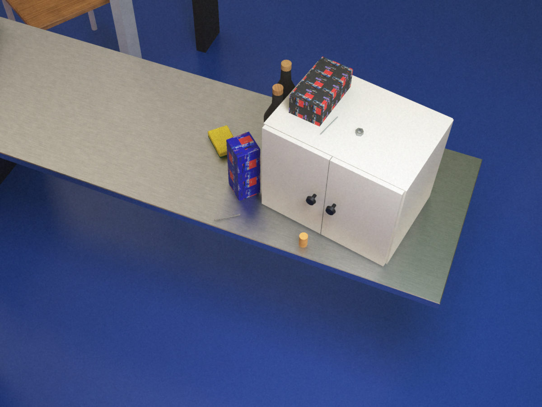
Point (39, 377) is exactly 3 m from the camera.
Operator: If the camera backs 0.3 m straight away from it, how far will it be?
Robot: 3.3 m.
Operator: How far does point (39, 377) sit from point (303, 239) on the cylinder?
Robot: 1.39 m.
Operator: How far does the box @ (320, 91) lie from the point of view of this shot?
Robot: 2.18 m.
